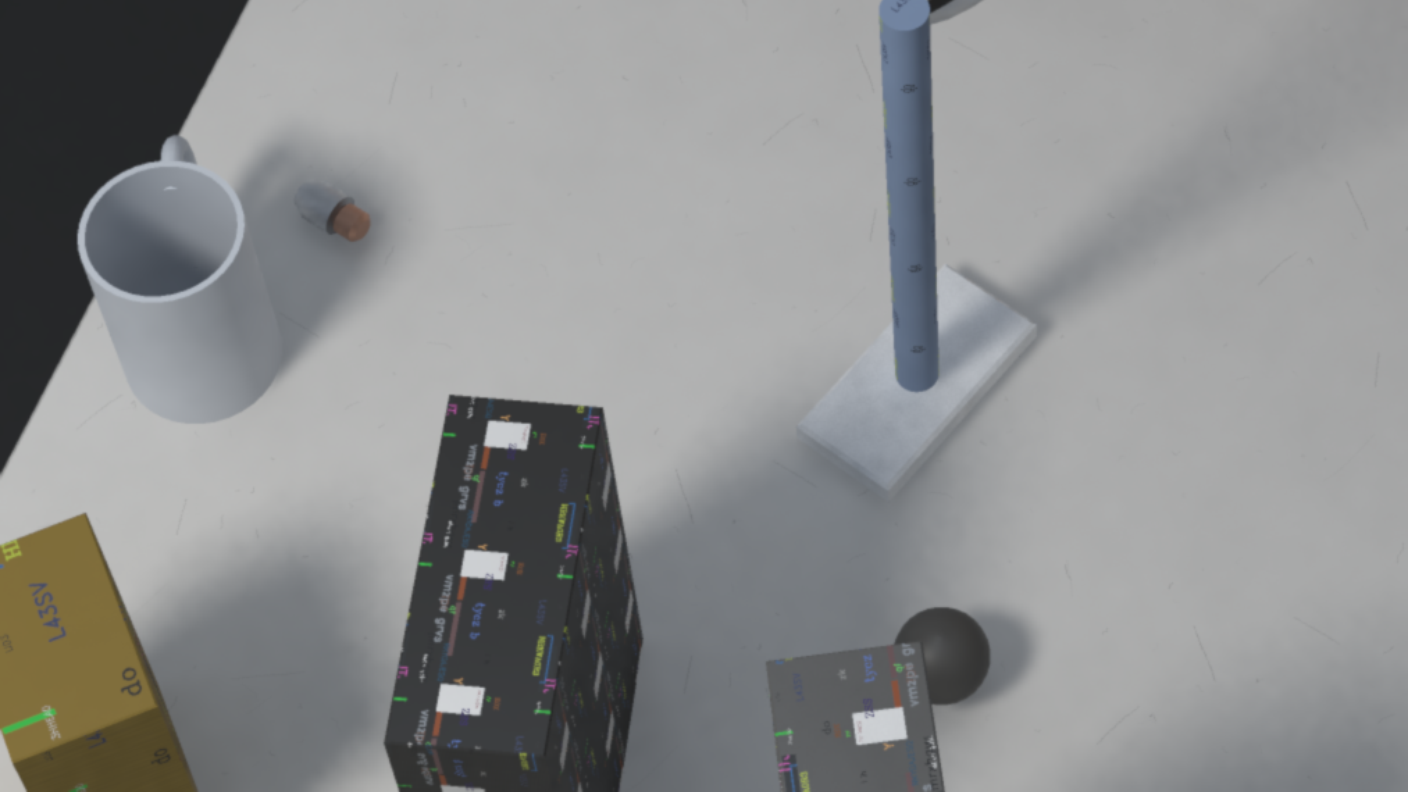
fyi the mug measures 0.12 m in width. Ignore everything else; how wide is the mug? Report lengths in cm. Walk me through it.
Physical span ≈ 12.0 cm (given)
Answer: 12.0 cm
